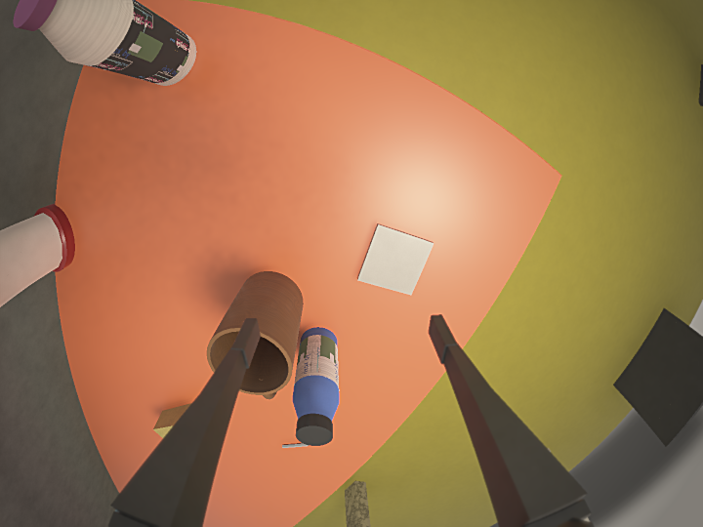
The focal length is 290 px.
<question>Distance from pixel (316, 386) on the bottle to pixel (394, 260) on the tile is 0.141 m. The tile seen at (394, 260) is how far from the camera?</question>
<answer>The camera is 0.286 m from the tile seen at (394, 260).</answer>
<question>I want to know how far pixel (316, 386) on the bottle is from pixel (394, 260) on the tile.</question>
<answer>I'll go with the given 0.141 m.</answer>
